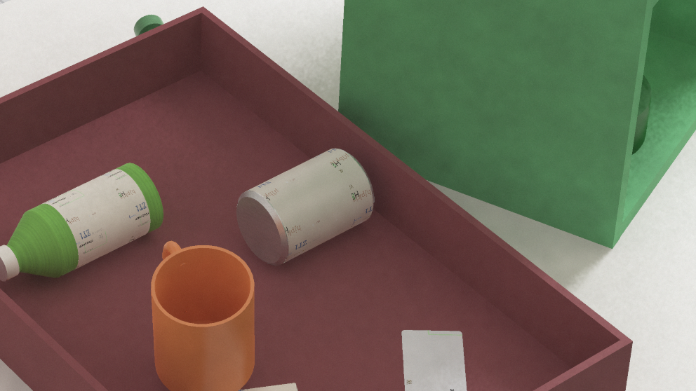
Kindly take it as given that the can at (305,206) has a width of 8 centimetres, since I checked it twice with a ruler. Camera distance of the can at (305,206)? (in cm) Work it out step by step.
Physical size ≈ 8.0 cm (from the question)
Edge pixels: (287, 171), (323, 242)
Size in pixels = √((323 − 287)² + (242 − 171)²) = 80 px
Focal length ≈ 2760 px
Distance from the camera = focal length × physical size ÷ size in pixels = 2760 × 8.0 ÷ 80 = 276.0 cm
